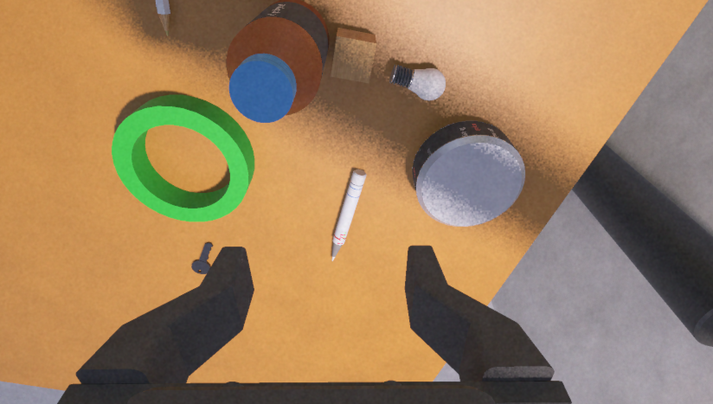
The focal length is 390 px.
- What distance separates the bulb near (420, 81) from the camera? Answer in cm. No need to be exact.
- 28 centimetres
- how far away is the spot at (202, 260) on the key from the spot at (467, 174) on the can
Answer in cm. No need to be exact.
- 27 centimetres
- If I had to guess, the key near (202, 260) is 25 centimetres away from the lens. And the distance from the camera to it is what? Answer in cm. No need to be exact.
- 40 centimetres
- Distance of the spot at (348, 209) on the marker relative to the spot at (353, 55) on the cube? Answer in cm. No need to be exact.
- 14 centimetres
